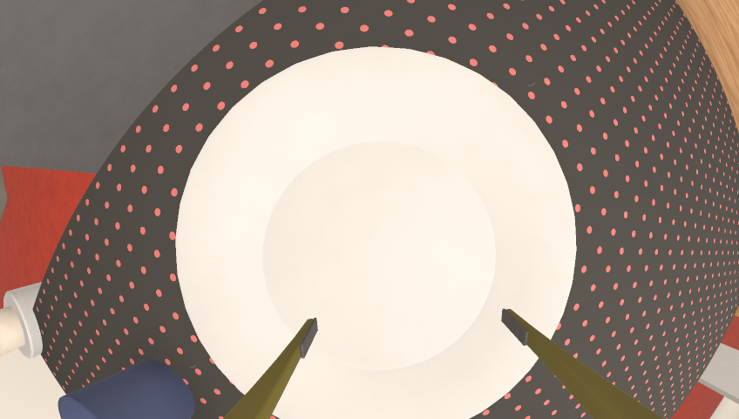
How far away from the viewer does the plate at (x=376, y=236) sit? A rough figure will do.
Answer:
7 inches from the camera.
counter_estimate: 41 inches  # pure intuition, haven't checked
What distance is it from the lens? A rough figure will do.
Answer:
It's 7 inches away.
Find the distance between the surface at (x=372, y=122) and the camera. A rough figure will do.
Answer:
The surface at (x=372, y=122) sits about 7 inches away.
